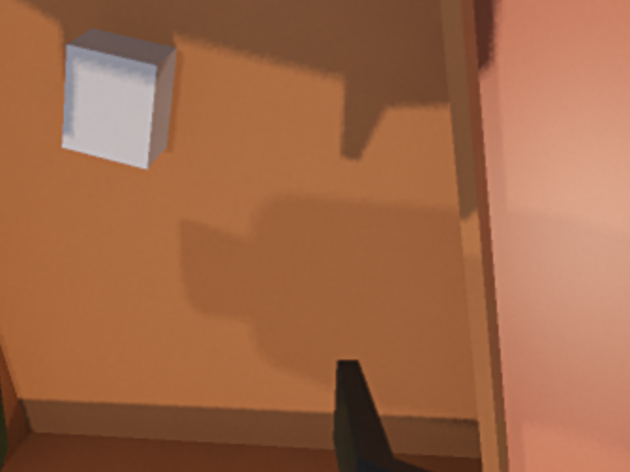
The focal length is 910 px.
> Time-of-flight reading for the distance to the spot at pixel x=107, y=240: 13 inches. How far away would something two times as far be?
26 inches
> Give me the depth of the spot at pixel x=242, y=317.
about 13.1 inches
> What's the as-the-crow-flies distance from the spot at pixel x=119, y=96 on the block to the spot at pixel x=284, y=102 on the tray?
about 2.1 inches
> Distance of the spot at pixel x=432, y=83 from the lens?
about 10.9 inches
